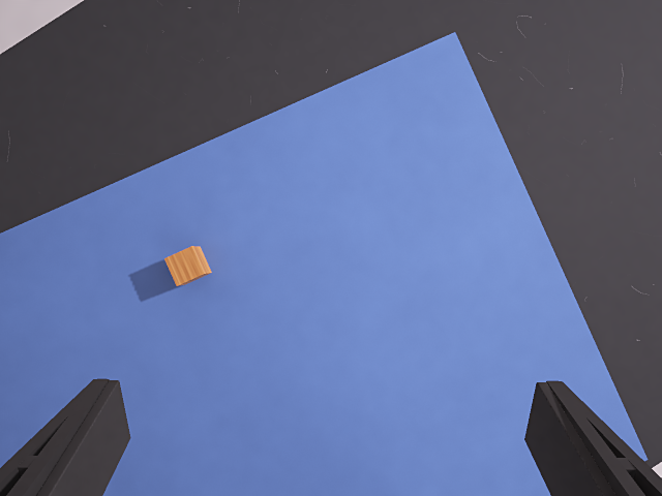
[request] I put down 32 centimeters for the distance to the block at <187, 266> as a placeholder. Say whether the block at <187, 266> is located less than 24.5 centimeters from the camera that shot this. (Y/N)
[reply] N
